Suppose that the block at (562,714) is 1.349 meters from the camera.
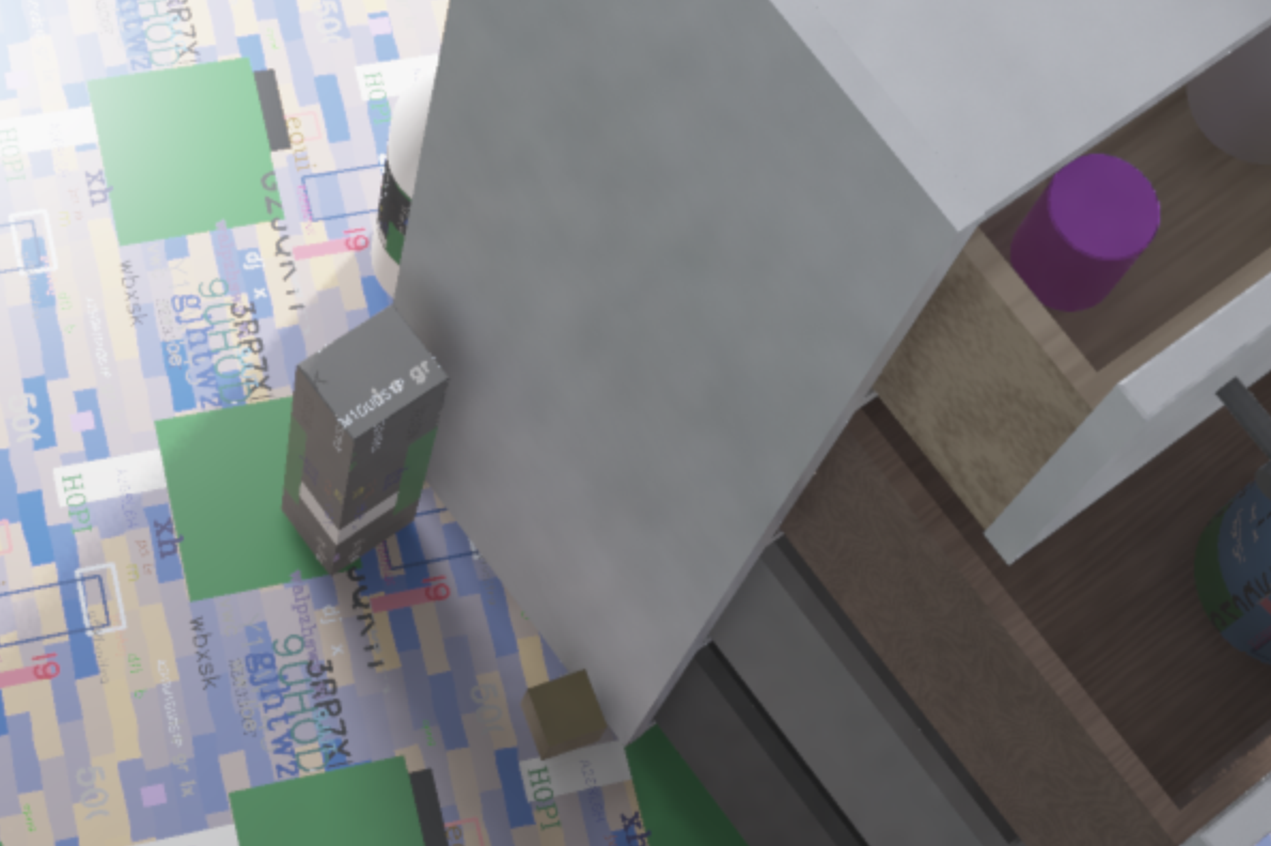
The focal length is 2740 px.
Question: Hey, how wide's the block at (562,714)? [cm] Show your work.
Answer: Distance ~ 134.9 cm, as given
Endpoints: (531, 726), (597, 702)
Size in the image = sqrt((597 - 531)**2 + (726 - 702)**2) = 70 px
Physical size = distance * size in the image / focal length = 134.9 * 70 / 2740 = 3.4 cm
